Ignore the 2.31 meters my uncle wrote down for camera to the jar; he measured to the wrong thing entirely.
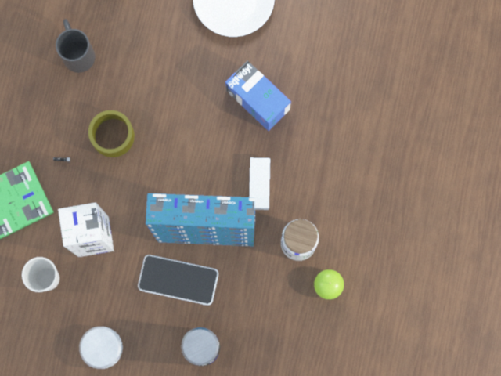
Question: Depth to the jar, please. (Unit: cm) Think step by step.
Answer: Real span ≈ 7.3 cm
Endpoints: (281, 240), (318, 240)
Span in pixels = 318 - 281 = 37 px
Focal length ≈ 1140 px
Distance = focal length · real span / span in pixels = 1140 · 7.3 / 37 = 224.9 cm
